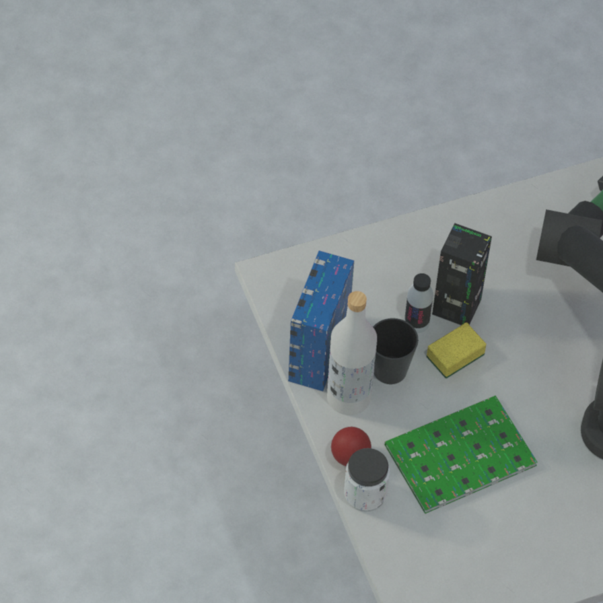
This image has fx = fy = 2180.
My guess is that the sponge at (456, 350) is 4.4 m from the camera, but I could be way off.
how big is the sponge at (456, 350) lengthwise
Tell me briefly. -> My estimate is 0.1 m.
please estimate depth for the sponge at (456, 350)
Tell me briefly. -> That's 3.8 m.
